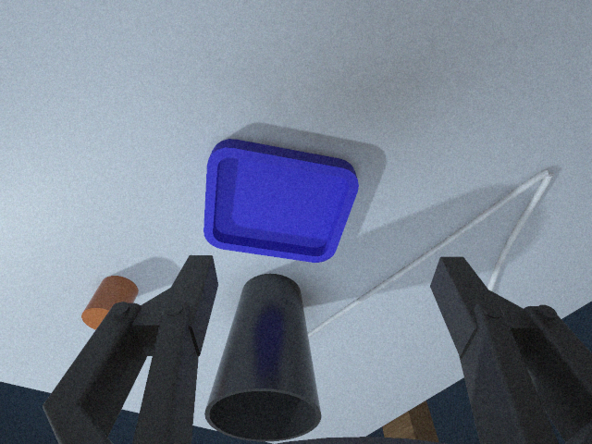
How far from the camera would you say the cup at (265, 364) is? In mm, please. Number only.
212

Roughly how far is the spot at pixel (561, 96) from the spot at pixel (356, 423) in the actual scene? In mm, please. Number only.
443

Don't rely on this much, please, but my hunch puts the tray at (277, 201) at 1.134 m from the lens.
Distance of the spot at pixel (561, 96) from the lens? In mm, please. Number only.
201

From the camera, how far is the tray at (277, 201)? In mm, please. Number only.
241

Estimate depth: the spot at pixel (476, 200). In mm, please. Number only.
245

